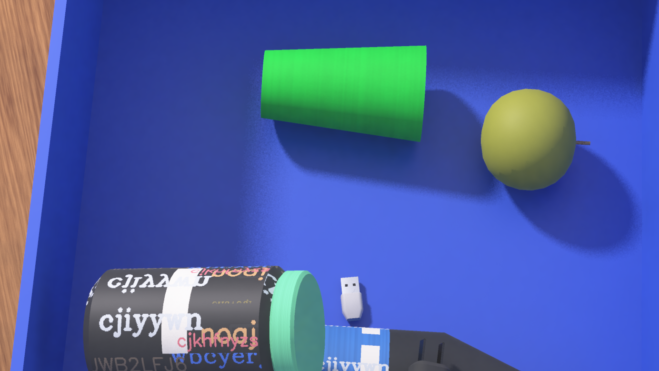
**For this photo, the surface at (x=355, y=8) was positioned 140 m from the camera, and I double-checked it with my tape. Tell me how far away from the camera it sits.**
I think there's been a mix-up: it looks like 142 cm, not 140 m.

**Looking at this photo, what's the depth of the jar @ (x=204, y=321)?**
115.7 cm

